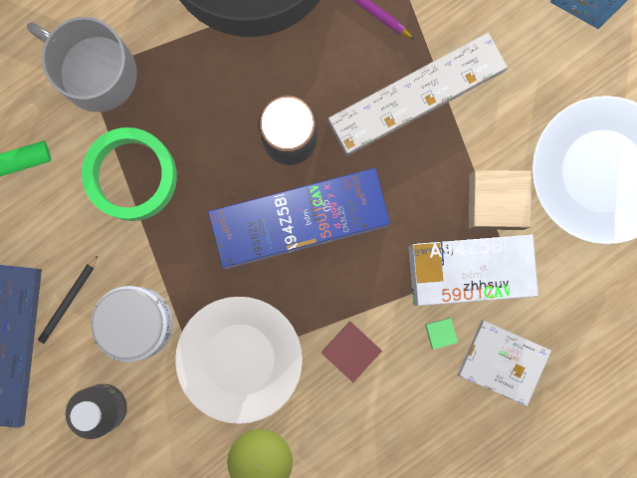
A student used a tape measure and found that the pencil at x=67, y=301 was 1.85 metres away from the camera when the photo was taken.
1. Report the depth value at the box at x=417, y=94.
1.83 metres
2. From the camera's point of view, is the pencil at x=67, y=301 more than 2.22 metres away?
No
